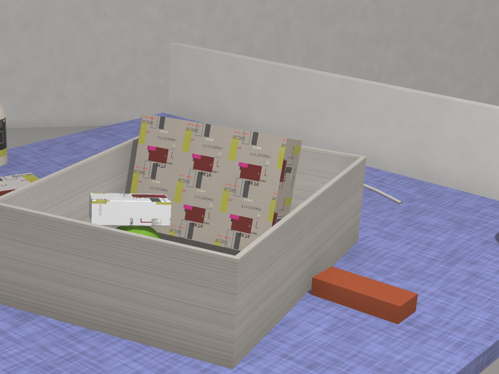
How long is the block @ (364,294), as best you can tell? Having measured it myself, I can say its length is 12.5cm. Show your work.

Actual size = 12.5 cm (as stated)
There's nothing to calculate: the length is 12.5 cm.
